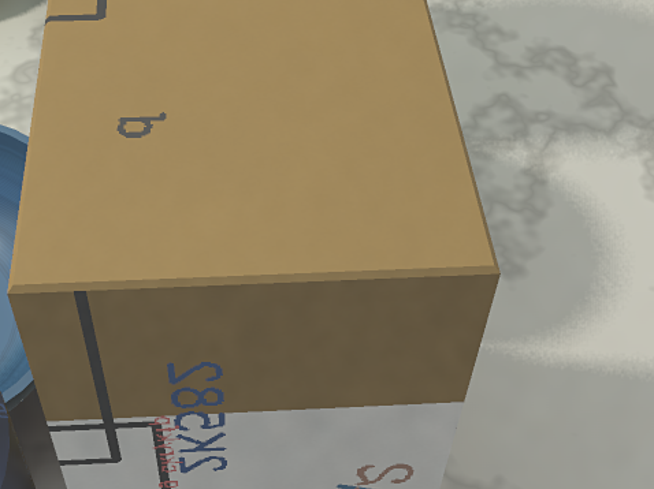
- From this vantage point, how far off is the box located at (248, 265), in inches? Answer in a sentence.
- That's 5.1 in.
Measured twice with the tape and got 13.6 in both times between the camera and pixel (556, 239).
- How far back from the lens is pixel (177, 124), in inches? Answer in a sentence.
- The depth is 5.8 in.
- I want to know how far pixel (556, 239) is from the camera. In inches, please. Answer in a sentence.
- It's 13.6 in.
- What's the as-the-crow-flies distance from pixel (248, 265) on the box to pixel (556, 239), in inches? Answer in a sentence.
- It comes to 9.2 in.
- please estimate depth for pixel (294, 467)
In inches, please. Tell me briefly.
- 6.5 in from the camera.
